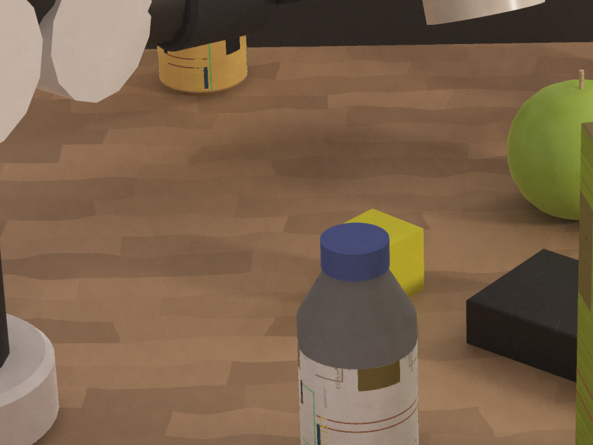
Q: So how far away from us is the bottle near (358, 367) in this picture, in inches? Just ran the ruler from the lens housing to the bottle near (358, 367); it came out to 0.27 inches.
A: About 45.5 inches, going by the photo. Is 0.27 inches a typo?
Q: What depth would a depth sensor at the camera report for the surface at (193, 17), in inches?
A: About 54.6 inches.
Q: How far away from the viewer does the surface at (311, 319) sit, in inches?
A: Its depth is about 45.7 inches.
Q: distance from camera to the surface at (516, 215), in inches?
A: I'd say 56.7 inches.
